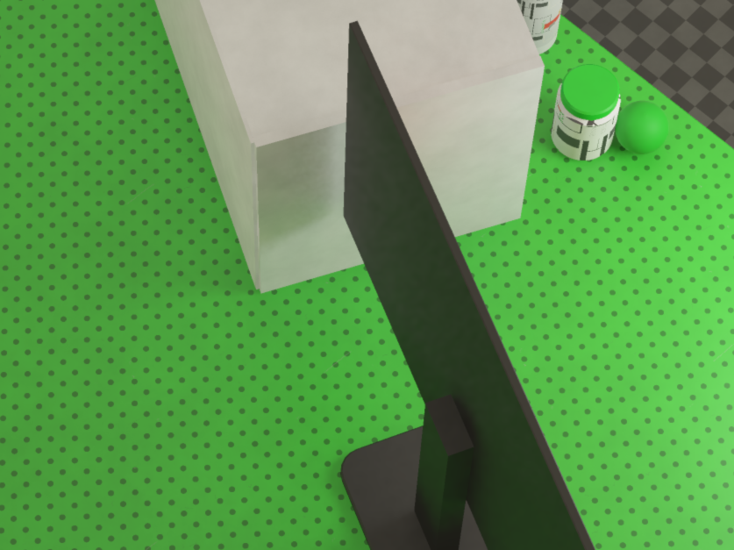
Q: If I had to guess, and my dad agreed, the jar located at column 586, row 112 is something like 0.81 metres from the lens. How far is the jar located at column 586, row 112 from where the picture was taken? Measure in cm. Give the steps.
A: Actual size ≈ 6.4 cm
Opposite edges: (555, 106), (616, 118)
Size in the image = sqrt((616 - 555)^2 + (118 - 106)^2) = 62 px
Focal length ≈ 2720 px
Depth = focal length * actual size / size in the image = 2720 * 6.4 / 62 = 280.8 cm
